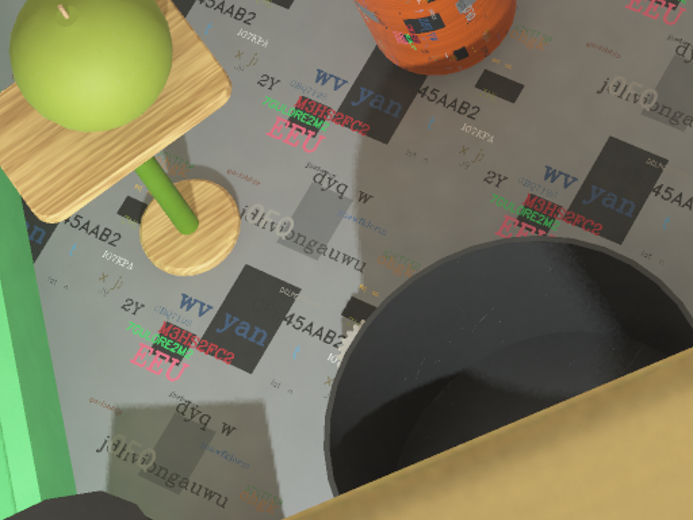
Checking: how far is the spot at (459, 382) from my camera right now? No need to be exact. 1.9 m.
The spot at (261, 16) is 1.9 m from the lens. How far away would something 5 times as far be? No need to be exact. 9.5 m.
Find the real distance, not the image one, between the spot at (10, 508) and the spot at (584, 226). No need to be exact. 0.3 m.
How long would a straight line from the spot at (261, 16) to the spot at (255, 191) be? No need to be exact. 0.1 m.
